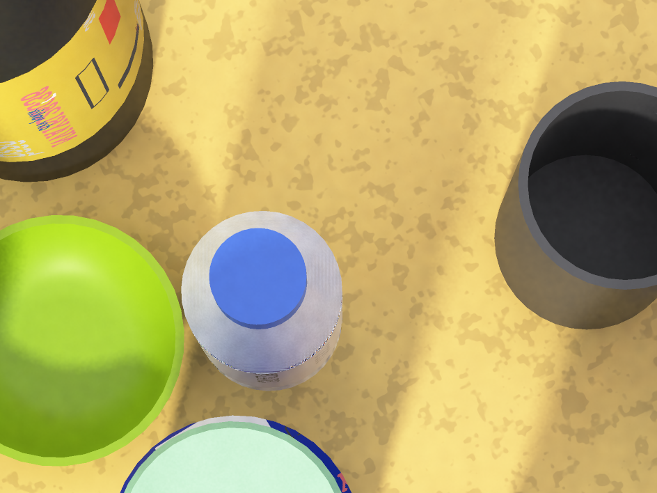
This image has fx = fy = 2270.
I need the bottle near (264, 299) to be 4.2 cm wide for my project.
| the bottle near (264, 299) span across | 5.1 cm |
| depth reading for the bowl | 80.2 cm |
